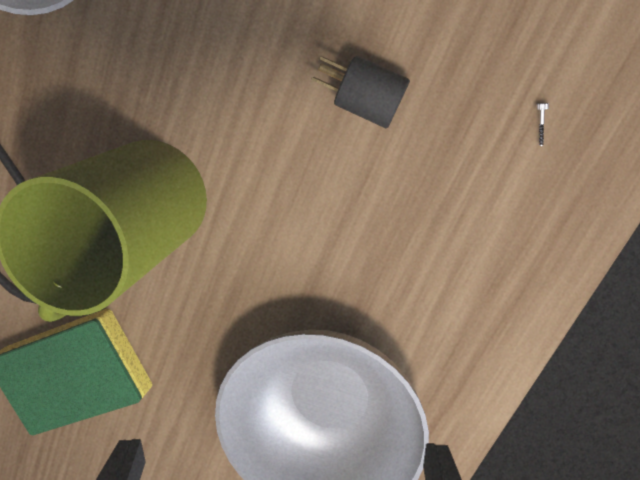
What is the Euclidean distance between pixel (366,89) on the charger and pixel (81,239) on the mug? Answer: About 20.7 cm apart.
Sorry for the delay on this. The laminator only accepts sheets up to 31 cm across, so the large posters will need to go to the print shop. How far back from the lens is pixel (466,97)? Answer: The camera is 36.5 cm from pixel (466,97).
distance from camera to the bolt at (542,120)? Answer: Looks like 35.6 cm.
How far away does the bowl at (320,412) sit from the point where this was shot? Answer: Approximately 45.2 cm.
